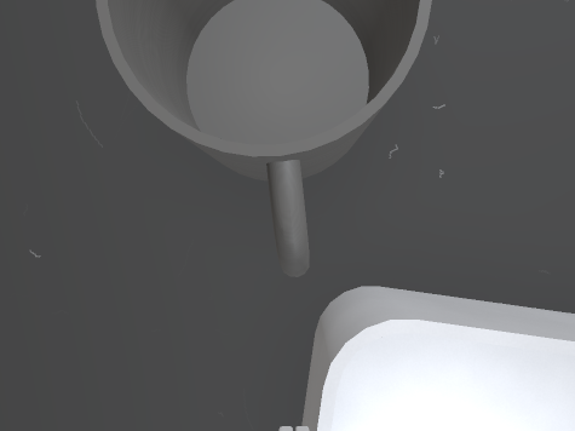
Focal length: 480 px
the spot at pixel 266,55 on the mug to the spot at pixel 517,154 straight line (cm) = 11.9
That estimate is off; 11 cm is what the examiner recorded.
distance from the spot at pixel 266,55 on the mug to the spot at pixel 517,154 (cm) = 11
